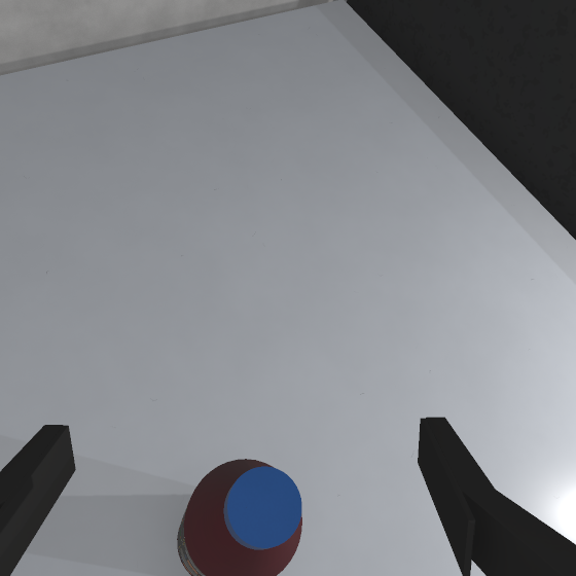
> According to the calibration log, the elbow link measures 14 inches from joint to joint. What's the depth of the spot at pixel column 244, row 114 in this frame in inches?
Looks like 22.3 inches.
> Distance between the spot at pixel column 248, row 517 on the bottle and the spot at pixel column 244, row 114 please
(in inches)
Looks like 18.1 inches.
